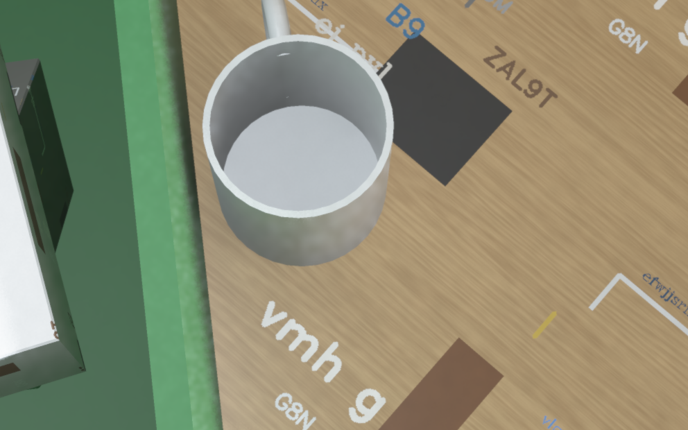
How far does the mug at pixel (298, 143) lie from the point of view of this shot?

about 85.4 cm

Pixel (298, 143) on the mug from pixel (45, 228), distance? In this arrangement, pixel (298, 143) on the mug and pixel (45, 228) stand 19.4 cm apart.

19.4 cm

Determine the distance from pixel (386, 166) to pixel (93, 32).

about 18.4 cm

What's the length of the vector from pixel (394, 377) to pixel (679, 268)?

about 14.6 cm

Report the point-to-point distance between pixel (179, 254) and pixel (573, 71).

about 29.1 cm

